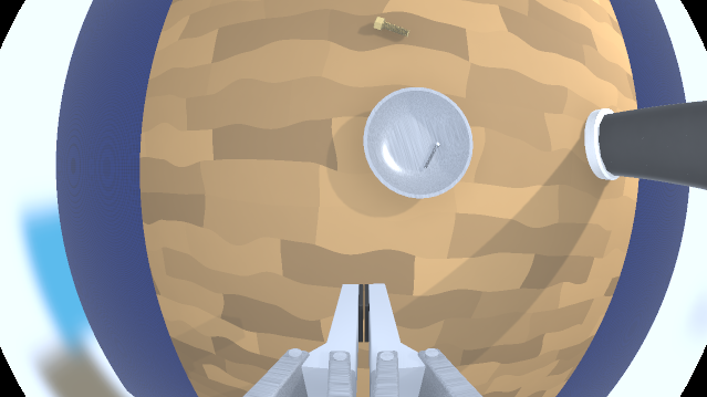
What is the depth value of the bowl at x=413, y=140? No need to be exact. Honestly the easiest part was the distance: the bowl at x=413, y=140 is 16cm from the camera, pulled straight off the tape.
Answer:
16cm
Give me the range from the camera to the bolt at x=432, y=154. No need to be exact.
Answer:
Approximately 16cm
